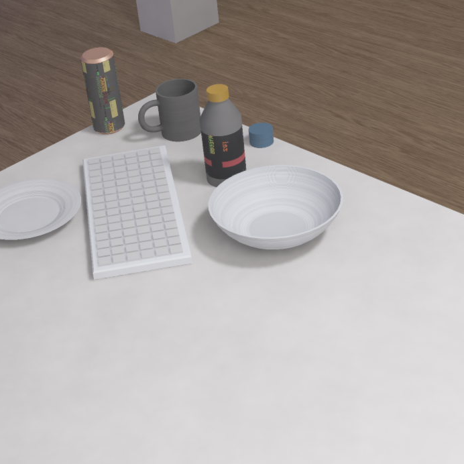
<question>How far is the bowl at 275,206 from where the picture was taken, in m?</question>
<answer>about 1.39 meters</answer>
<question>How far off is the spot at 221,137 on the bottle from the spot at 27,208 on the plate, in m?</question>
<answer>about 0.3 meters</answer>
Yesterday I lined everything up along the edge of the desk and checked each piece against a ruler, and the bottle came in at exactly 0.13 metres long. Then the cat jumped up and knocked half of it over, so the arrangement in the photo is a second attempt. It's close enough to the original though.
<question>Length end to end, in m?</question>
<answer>0.13 meters</answer>
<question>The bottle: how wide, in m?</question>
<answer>about 0.05 meters</answer>
